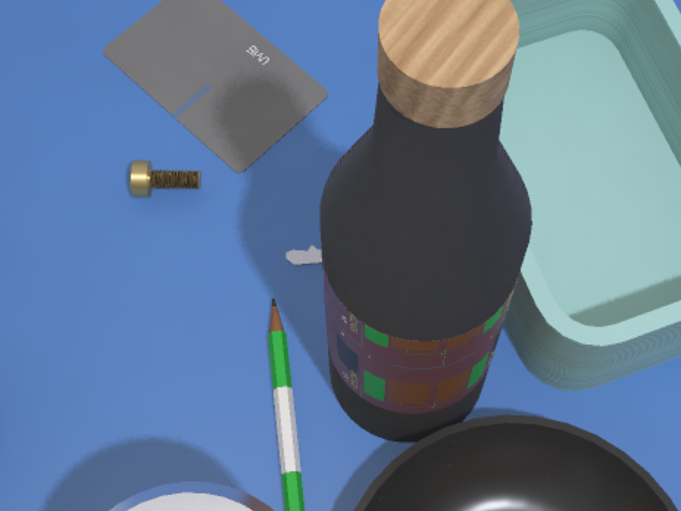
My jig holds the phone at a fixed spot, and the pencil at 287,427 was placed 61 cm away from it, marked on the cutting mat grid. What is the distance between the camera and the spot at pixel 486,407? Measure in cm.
~62.2 cm.

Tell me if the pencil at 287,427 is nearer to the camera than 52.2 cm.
No.

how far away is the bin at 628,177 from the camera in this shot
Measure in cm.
~66.8 cm.

